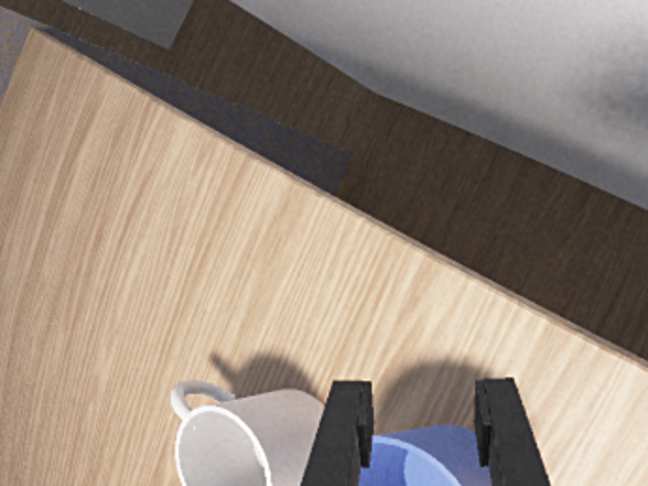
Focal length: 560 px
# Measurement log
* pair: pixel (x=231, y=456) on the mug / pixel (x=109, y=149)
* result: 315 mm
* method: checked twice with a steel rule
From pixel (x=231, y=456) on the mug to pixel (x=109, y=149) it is 315 mm.
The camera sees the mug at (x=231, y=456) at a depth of 375 mm.
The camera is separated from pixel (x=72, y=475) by 538 mm.
